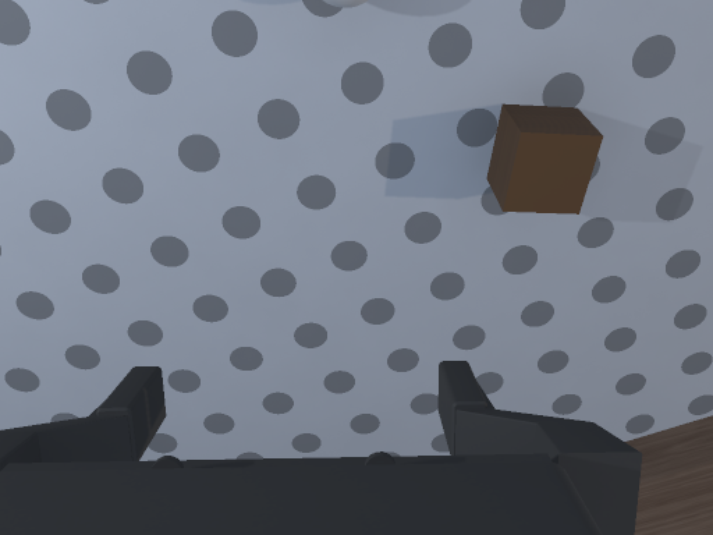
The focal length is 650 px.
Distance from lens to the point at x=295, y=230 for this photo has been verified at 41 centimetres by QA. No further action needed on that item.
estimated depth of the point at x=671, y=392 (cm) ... 51.8
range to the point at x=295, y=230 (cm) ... 41
